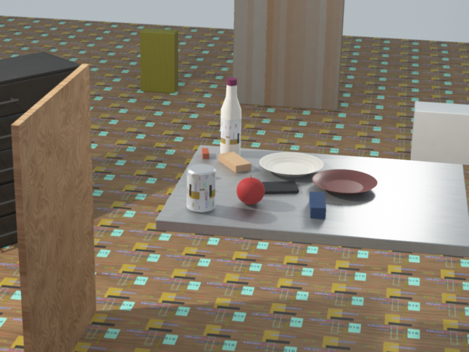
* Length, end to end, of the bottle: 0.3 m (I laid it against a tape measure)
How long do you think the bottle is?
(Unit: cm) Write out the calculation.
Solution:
Real size = 30.0 cm (given)
There's nothing to calculate: the length is 30.0 cm.
